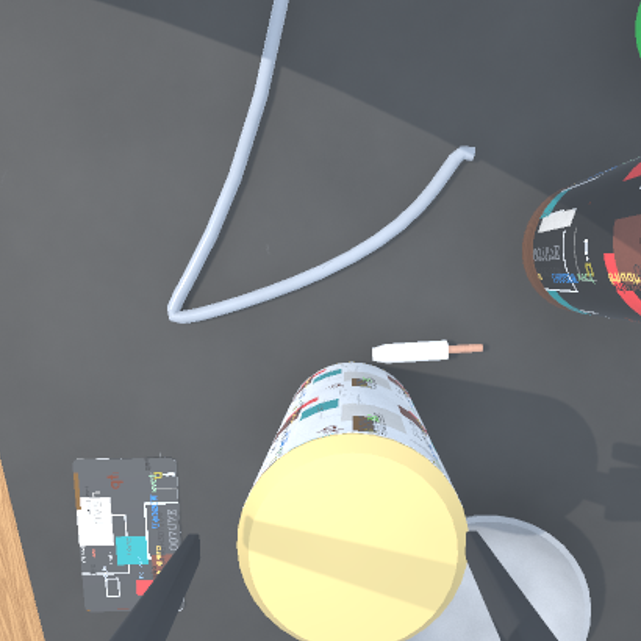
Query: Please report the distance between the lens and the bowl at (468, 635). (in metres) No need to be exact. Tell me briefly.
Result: 0.26 metres.
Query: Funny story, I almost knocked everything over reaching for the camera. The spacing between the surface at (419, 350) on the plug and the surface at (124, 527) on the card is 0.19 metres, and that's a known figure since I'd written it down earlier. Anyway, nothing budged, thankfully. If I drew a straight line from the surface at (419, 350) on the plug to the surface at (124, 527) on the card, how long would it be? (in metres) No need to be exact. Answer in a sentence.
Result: You said it's 0.19 metres.
